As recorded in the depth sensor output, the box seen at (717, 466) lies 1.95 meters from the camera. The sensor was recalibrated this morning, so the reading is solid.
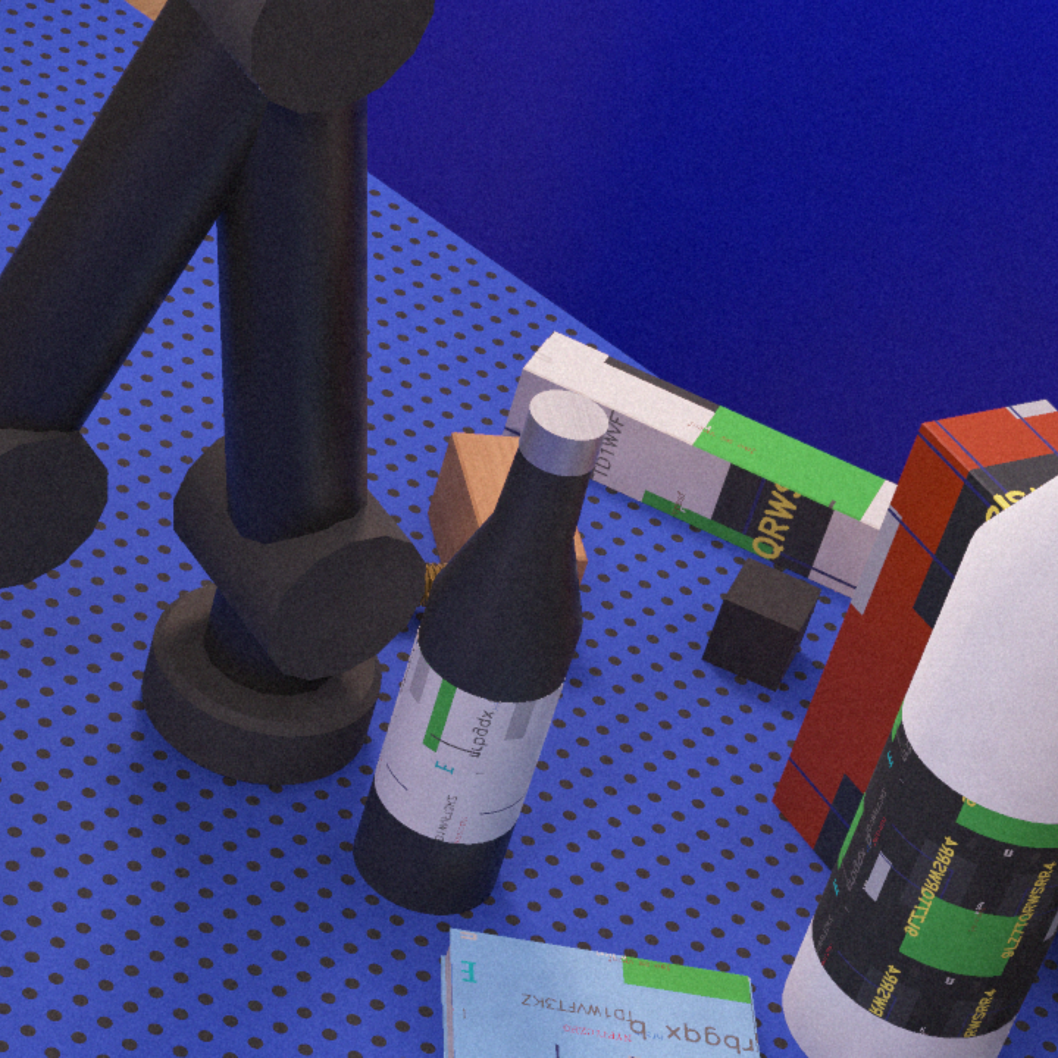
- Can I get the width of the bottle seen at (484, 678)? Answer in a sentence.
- The span of the bottle seen at (484, 678) from edge to edge is 0.07 meters.
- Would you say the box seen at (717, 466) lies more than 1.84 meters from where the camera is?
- Yes
